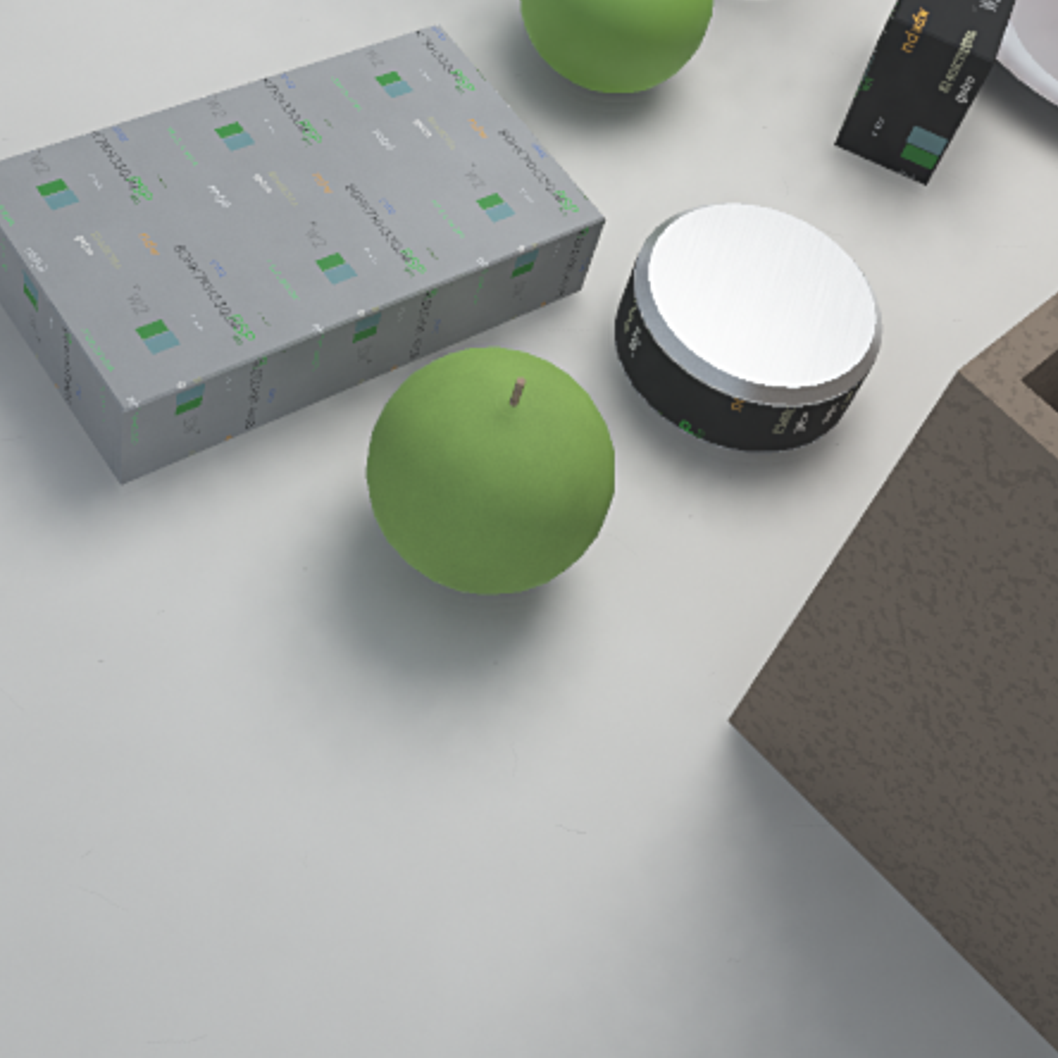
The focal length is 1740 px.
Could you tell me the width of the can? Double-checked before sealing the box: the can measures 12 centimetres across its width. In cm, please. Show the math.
Real size ≈ 12.0 cm (as stated)
No estimate is needed, so the answer is 12.0 cm.
